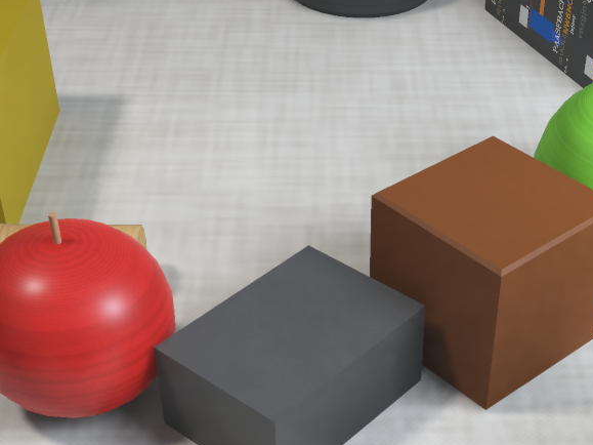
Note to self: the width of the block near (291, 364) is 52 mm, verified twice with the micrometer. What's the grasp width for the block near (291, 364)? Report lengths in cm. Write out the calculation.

Physical size = 5.2 cm, as given
There's nothing to calculate: the width is 5.2 cm.
